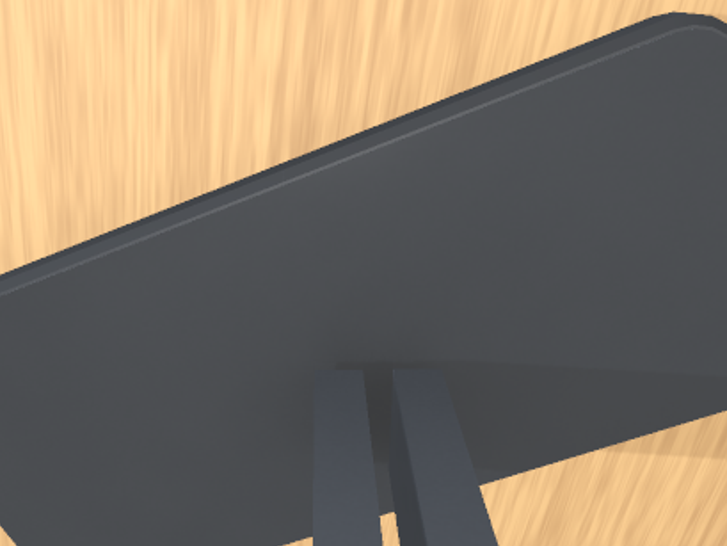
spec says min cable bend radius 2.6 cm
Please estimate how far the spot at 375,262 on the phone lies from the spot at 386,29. 3.7 cm.
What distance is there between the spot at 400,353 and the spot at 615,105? 5.3 cm.
